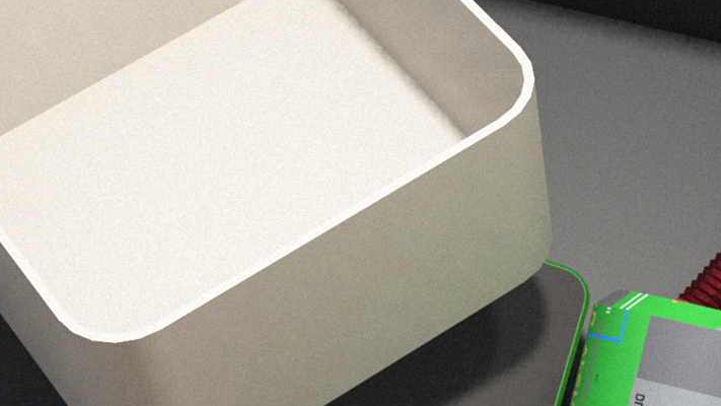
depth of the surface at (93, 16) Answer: 843 mm
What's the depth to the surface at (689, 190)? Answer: 896 mm
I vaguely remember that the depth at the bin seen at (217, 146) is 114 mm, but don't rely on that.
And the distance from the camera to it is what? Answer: 840 mm
